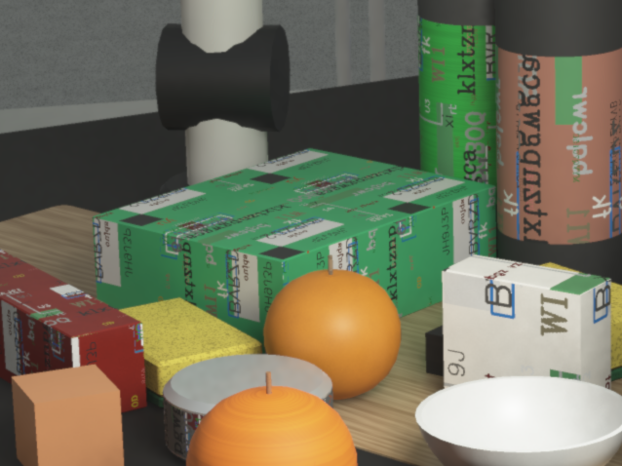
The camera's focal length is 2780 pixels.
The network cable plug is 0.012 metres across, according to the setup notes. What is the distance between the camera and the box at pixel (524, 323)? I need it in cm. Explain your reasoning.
Actual span ≈ 5.7 cm
Edges: (526, 376), (527, 265)
Apparent span = √((527 - 526)² + (376 - 265)²) = 111 px
Distance = focal length · actual span / apparent span = 2780 · 5.7 / 111 = 142.8 cm
